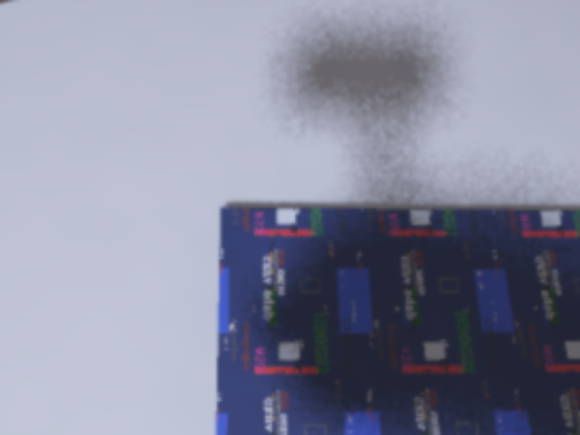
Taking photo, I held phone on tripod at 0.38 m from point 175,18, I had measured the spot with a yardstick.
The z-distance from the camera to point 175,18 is 0.38 m.
